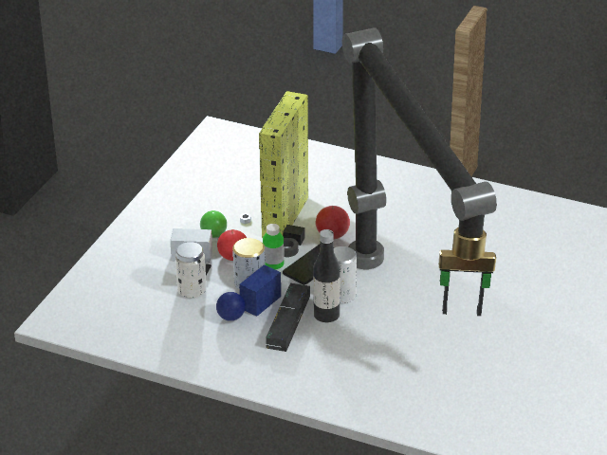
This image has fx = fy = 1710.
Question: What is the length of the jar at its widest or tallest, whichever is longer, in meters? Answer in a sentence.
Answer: The overall length of the jar works out to 0.13 m.

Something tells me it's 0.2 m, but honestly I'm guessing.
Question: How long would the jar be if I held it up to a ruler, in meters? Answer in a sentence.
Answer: The longest visible dimension of the jar is 0.13 m.

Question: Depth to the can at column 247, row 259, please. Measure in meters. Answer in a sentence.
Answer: The distance from the camera to the can at column 247, row 259 is 3.93 m.

